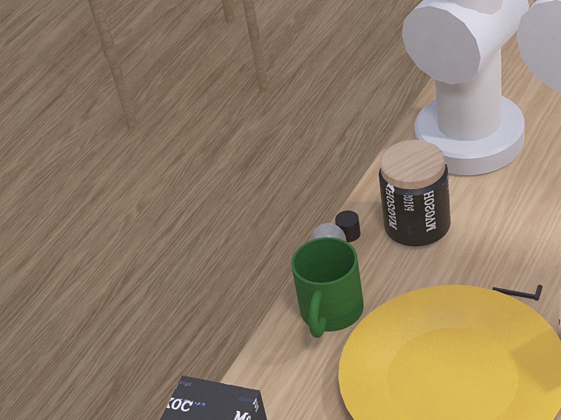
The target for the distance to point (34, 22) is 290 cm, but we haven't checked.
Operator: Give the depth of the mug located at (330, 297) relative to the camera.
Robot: 122 cm.
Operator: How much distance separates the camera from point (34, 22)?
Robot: 359 cm.
